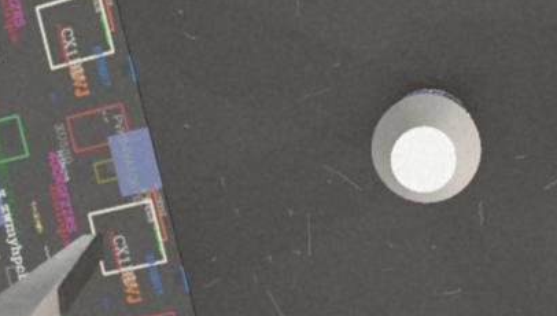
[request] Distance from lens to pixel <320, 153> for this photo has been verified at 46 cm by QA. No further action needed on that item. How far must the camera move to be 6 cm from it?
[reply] 40 cm
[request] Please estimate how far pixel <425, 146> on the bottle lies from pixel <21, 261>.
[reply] 92.4 cm
